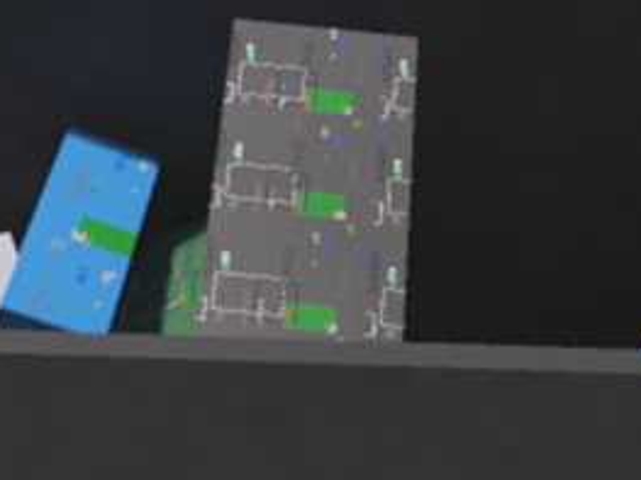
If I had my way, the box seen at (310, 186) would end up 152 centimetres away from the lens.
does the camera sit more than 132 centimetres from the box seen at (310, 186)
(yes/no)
No

